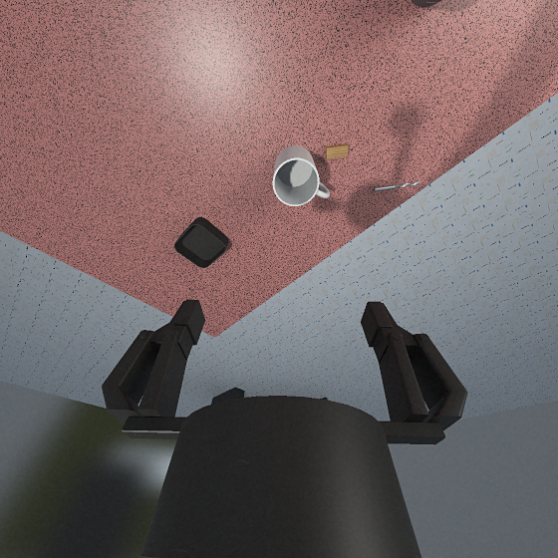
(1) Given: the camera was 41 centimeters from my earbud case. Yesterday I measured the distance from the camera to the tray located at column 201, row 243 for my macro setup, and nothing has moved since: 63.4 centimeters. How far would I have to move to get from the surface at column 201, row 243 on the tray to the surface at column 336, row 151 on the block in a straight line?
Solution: I get 41.6 centimeters.
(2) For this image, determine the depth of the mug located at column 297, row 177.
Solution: The depth is 50.9 centimeters.
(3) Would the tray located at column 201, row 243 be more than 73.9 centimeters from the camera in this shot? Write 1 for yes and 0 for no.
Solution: 0
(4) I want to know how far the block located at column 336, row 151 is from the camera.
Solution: The camera is 45.9 centimeters from the block located at column 336, row 151.
